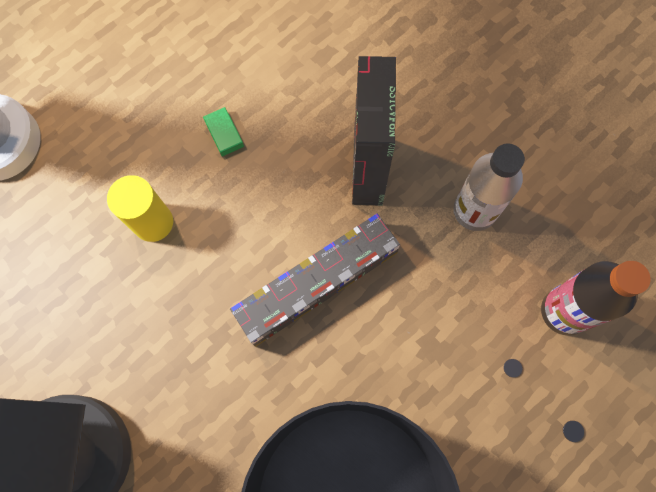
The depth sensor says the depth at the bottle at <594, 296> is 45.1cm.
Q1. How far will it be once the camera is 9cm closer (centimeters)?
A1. That would be 36.1cm.

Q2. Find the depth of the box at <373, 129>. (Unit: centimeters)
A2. The z-distance from the camera to the box at <373, 129> is 45.3cm.

